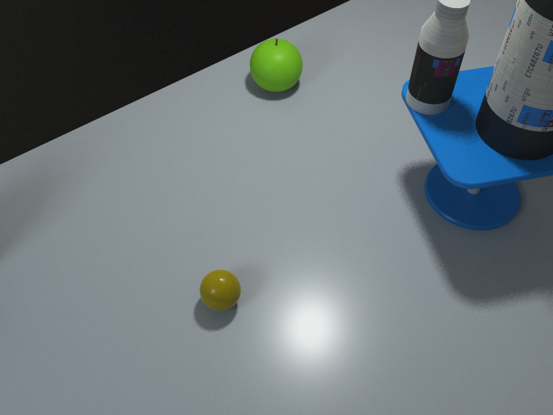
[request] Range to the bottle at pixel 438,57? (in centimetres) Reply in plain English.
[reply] Its depth is about 61.5 centimeters.
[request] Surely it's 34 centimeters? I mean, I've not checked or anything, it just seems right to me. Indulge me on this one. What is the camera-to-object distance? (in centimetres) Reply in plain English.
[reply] Somewhere near 61.5 centimeters.
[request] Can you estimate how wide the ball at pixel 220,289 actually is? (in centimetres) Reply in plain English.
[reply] About 4.2 centimeters across.
